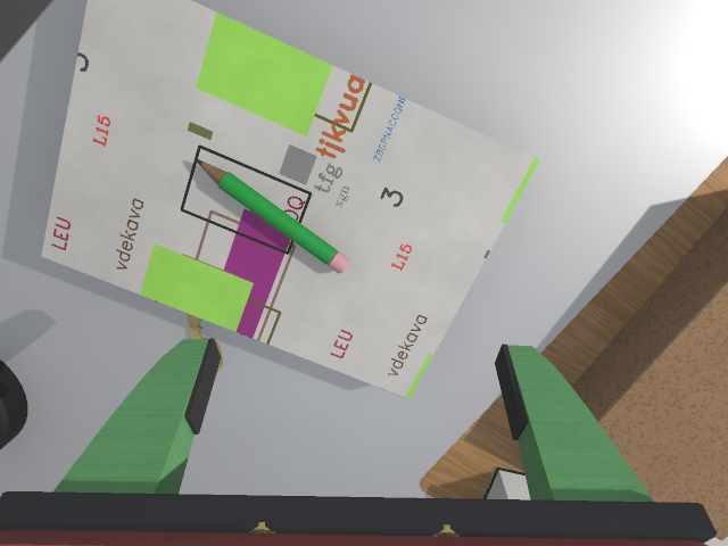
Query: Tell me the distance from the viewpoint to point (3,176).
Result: roughly 10.2 in
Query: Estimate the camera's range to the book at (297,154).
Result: roughly 8.8 in
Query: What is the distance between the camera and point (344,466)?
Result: roughly 12.6 in
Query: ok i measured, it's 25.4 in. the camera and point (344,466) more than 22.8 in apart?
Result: yes
